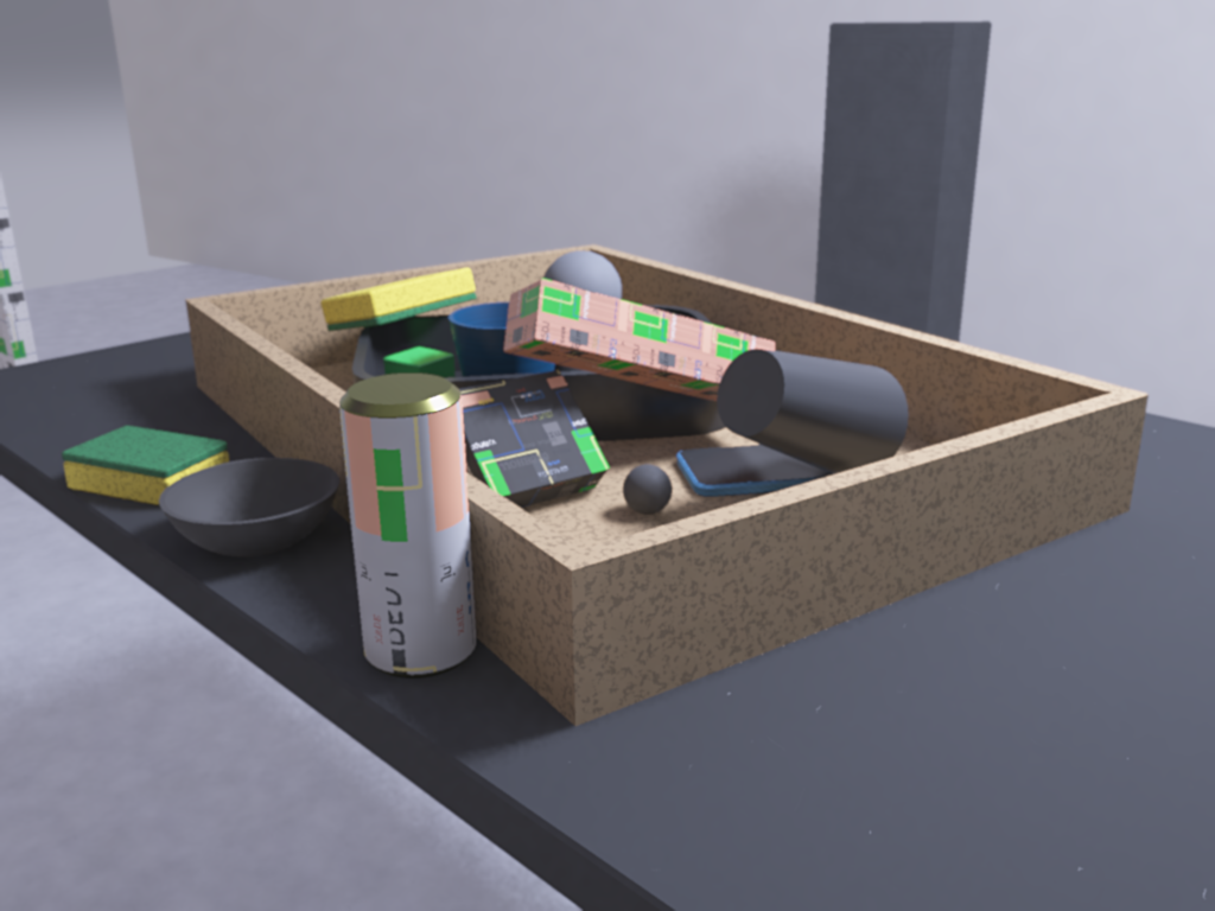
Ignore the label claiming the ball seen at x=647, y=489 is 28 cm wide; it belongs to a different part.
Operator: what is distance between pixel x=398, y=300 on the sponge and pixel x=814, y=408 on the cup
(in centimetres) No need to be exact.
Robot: About 39 cm.
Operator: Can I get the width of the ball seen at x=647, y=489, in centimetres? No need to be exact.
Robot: Maybe 3 cm.
